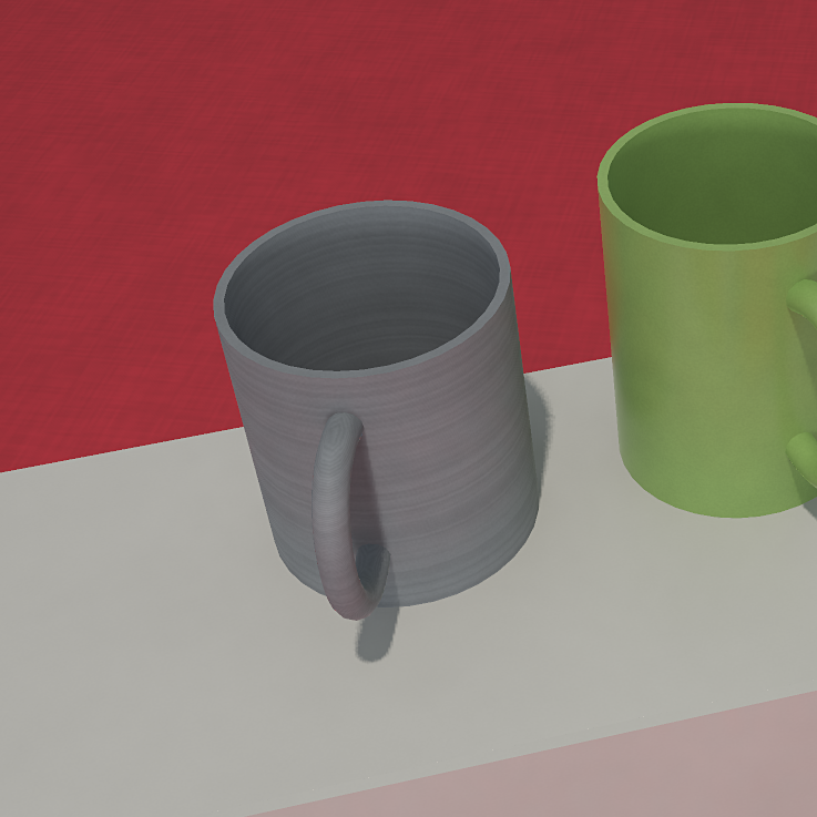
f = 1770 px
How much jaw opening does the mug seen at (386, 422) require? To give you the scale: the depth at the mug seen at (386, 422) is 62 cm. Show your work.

Distance from the camera ~ 62.0 cm, as given
Edge pixels: (247, 440), (522, 366)
Span in pixels = sqrt((522 - 247)**2 + (440 - 366)**2) = 285 px
Actual span = distance from the camera * span in pixels / focal length = 62.0 * 285 / 1770 = 10.0 cm
